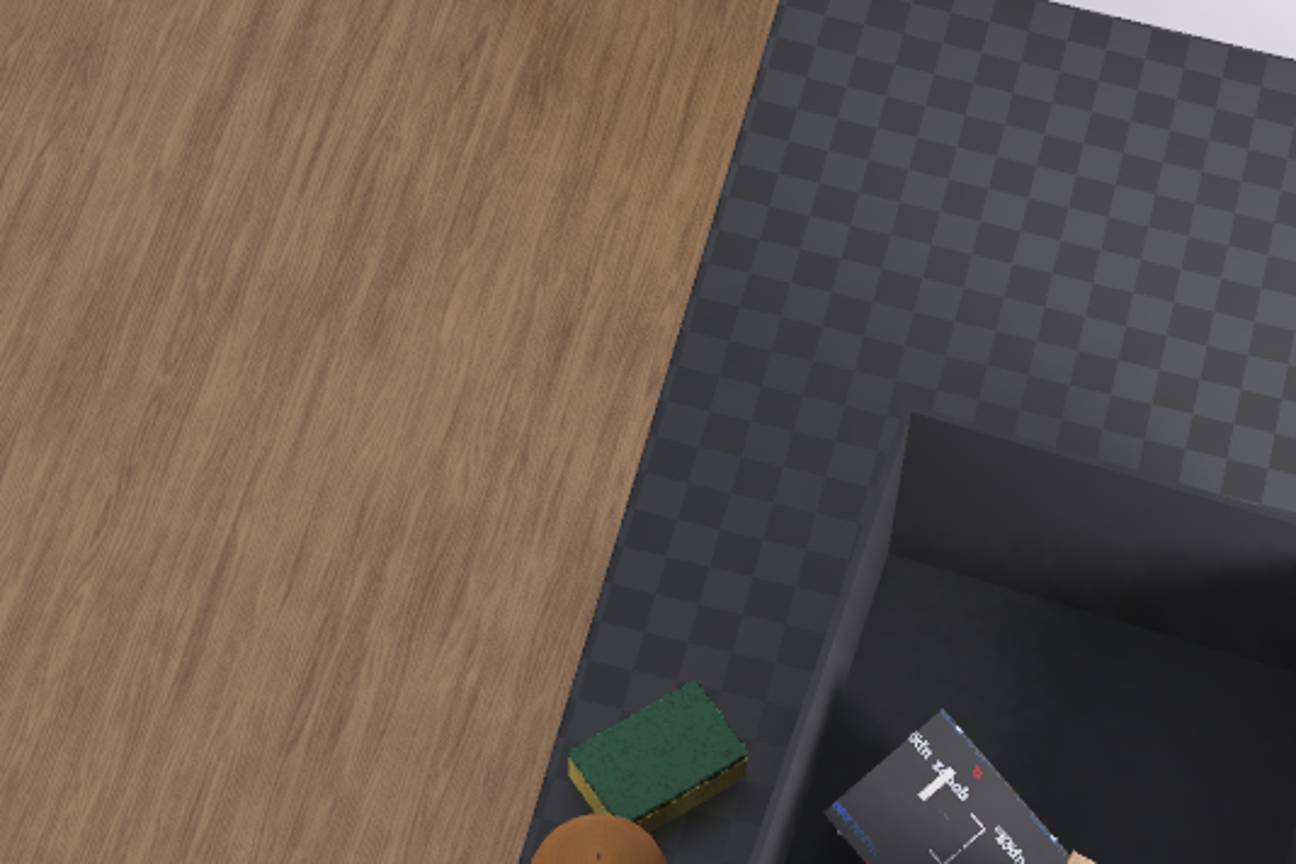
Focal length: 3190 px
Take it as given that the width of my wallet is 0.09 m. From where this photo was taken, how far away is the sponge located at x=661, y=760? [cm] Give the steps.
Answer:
Physical size ~ 6.5 cm
Endpoints: (632, 717), (685, 809)
Size in the image = sqrt((685 - 632)**2 + (809 - 717)**2) = 106 px
Depth = focal length * physical size / size in the image = 3190 * 6.5 / 106 = 195.6 cm
